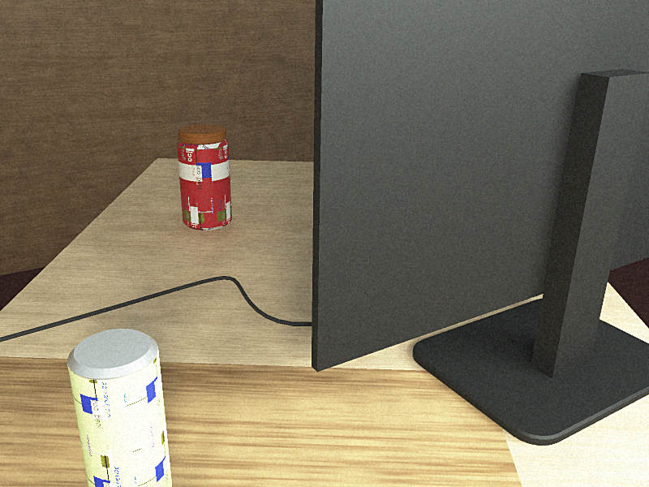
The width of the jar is 7.1 centimetres.
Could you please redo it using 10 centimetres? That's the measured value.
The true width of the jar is 10 centimetres.
